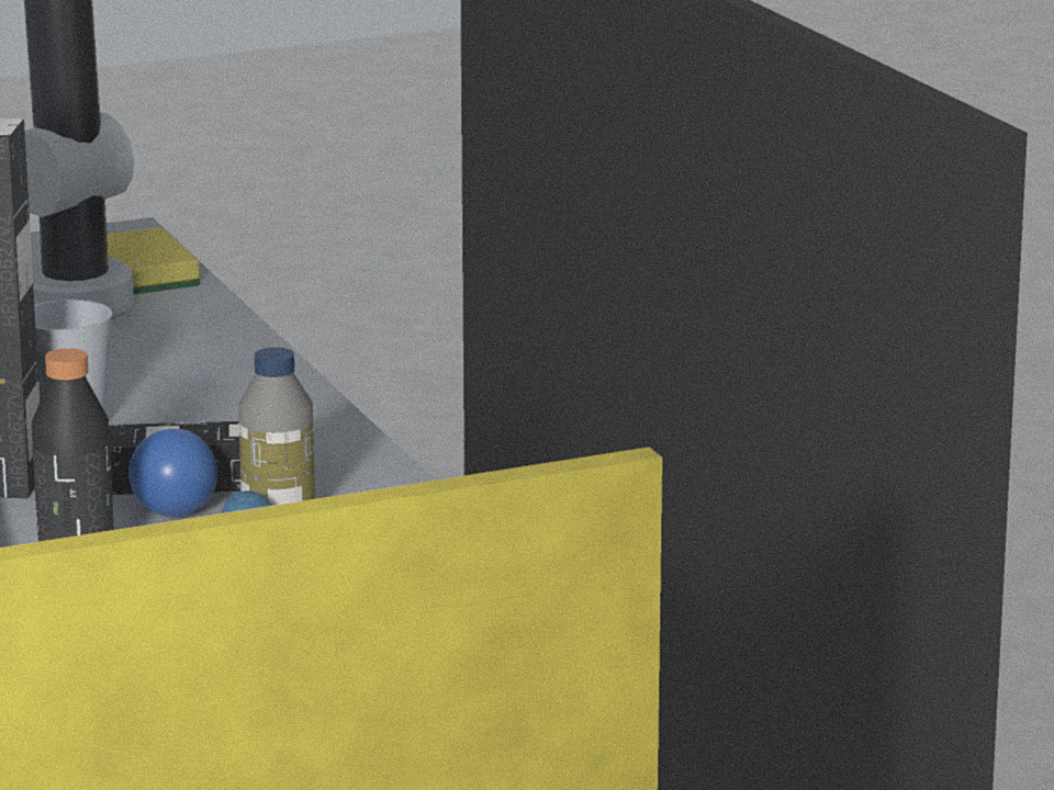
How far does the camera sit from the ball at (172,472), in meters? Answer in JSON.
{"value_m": 2.49}
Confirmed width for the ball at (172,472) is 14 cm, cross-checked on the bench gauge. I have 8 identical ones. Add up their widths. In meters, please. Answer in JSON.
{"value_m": 1.12}
